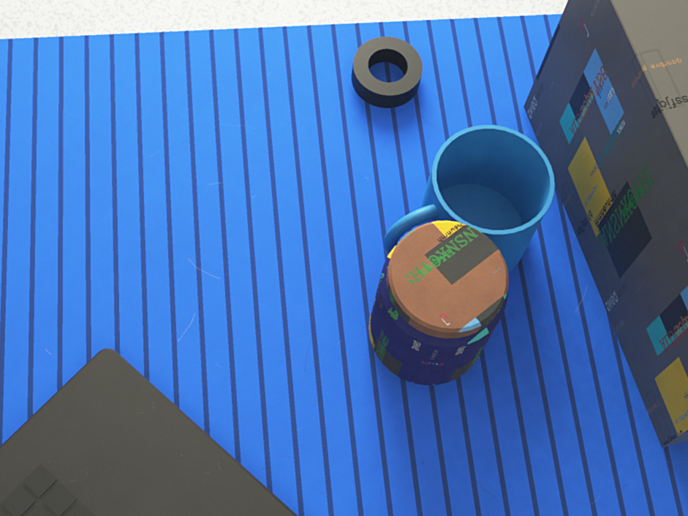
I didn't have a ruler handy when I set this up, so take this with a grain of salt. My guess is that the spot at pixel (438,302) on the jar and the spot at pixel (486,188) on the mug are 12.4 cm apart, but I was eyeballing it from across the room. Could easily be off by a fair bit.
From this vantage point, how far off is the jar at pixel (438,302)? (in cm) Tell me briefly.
About 66.7 cm from the camera.
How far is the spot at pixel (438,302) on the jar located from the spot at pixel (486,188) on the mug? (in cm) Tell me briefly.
They're about 18.3 cm apart.
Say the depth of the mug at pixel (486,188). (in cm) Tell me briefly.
82.3 cm, roughly.
